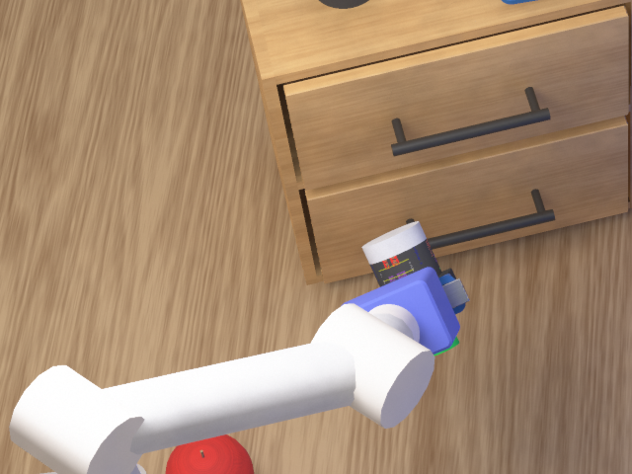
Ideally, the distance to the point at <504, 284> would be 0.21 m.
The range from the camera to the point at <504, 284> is 2.14 m.
